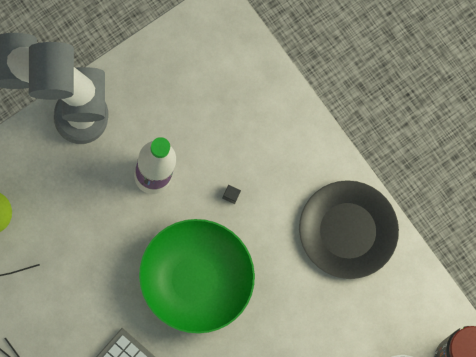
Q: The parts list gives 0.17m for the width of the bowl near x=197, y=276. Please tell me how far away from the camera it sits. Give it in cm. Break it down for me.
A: Actual size ≈ 17.0 cm (given)
Edges: (156, 316), (237, 236)
Size in pixels = sqrt((237 - 156)^2 + (316 - 236)^2) = 114 px
Focal length ≈ 2420 px
Depth = focal length * actual size / size in pixels = 2420 * 17.0 / 114 = 360.9 cm
